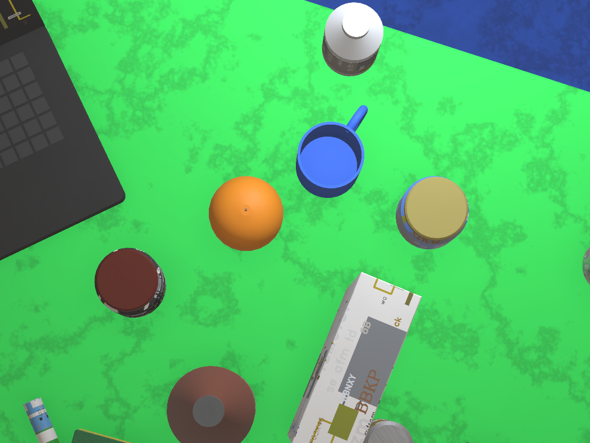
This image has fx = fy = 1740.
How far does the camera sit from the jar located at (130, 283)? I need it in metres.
Its depth is about 1.87 m.

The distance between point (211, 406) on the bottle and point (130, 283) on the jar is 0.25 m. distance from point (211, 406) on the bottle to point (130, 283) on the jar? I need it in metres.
0.25 m, as you mentioned.

